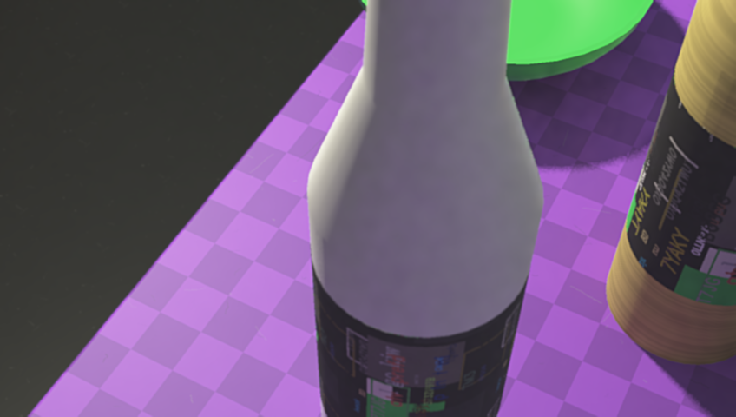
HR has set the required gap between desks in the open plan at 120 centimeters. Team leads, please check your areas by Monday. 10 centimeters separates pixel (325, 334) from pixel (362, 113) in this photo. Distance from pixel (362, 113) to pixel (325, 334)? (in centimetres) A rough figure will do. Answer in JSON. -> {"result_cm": 10}
